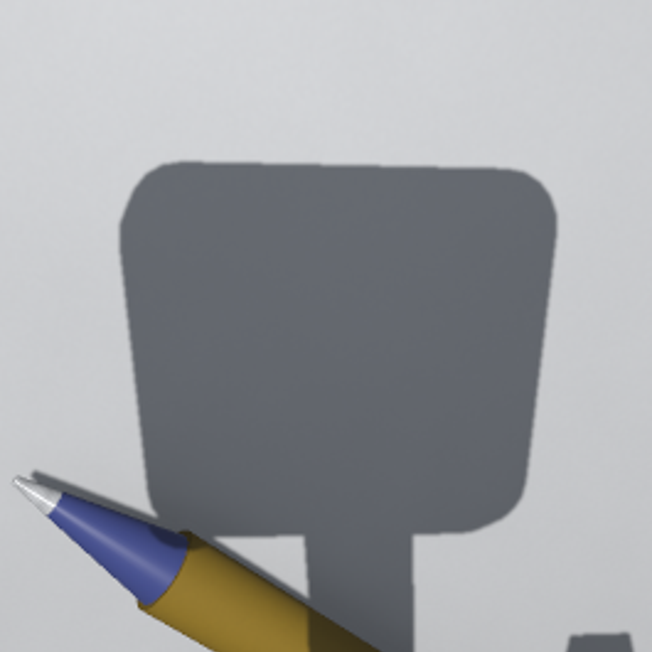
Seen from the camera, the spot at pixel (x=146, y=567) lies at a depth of 9.5 cm.
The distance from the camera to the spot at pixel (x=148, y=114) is 8.8 cm.
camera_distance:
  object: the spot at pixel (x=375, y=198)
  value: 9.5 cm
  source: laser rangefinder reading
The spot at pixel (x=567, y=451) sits 11.1 cm from the camera.
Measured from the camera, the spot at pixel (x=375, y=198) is 9.5 cm away.
